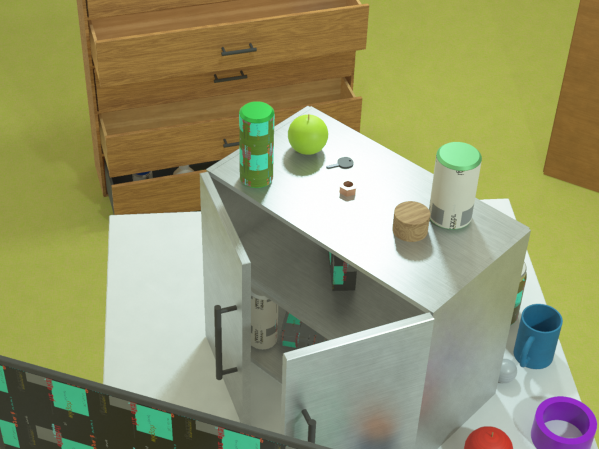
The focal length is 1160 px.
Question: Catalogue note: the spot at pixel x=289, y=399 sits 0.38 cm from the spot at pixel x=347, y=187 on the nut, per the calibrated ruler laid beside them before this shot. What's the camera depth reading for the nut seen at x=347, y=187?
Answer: ~1.82 m

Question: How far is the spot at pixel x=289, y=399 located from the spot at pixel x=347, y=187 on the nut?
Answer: 0.38 cm can't be right. It looks like about 0.38 m.

